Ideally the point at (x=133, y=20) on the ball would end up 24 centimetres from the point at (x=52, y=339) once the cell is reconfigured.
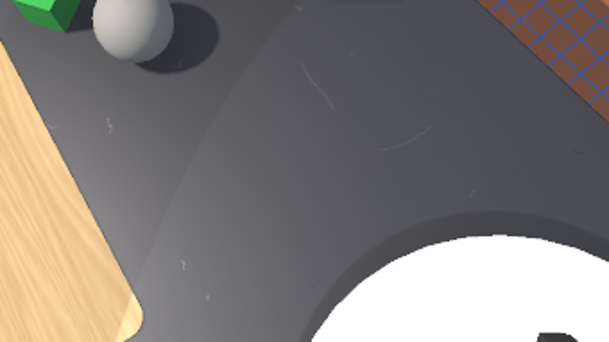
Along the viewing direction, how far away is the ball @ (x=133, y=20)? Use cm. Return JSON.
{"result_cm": 37.2}
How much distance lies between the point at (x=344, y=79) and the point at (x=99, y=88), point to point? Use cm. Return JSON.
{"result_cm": 13.6}
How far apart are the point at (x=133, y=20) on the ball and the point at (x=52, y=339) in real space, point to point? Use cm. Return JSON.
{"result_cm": 16.7}
